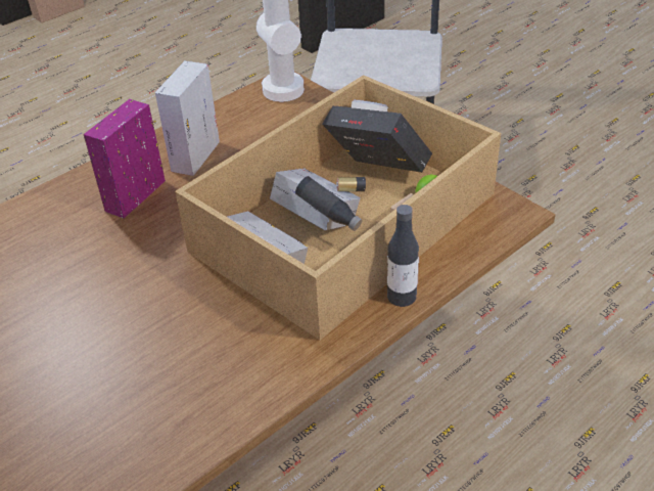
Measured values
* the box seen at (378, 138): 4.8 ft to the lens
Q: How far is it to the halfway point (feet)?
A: 2.4 ft
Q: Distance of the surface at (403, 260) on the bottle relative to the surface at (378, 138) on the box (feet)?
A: 1 ft
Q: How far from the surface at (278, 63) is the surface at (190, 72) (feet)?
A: 0.8 ft
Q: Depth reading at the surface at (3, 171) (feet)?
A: 8.5 ft
